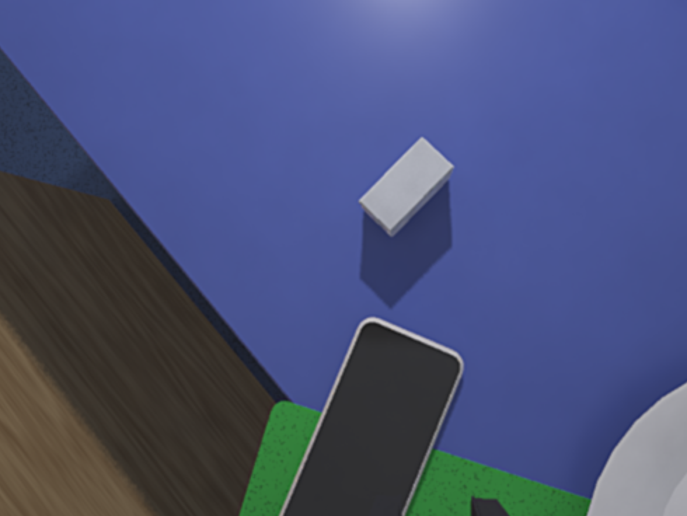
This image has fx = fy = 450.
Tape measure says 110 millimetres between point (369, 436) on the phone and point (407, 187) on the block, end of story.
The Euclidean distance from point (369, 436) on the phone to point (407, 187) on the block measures 110 millimetres.
